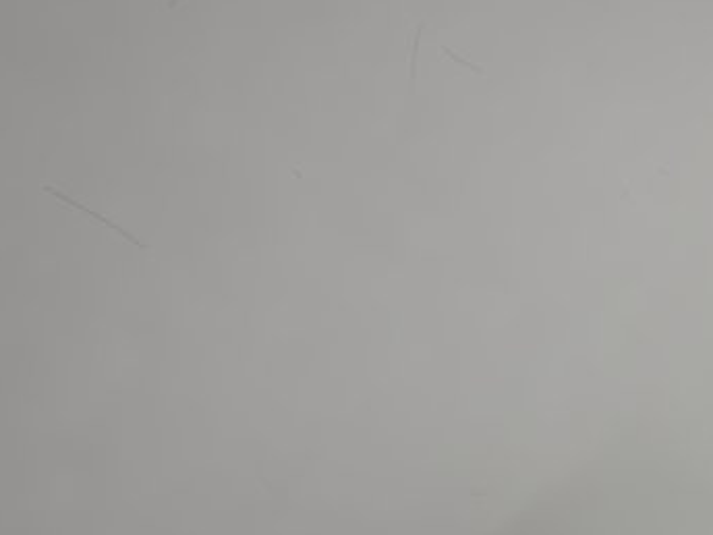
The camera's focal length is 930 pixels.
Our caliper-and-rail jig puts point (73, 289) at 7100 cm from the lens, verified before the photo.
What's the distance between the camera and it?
About 26.2 cm, going by the photo. Is 7100 cm a typo?
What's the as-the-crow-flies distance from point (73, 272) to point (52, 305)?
Around 1.1 cm.
